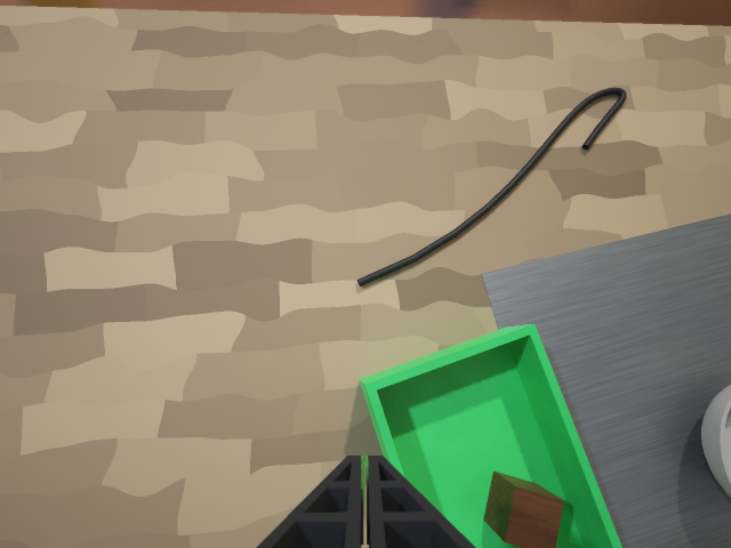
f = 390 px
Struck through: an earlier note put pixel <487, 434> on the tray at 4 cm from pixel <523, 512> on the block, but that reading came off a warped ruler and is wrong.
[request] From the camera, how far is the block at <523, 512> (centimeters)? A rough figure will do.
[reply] About 24 cm.
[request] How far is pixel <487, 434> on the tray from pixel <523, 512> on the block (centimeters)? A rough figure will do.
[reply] About 5 cm.
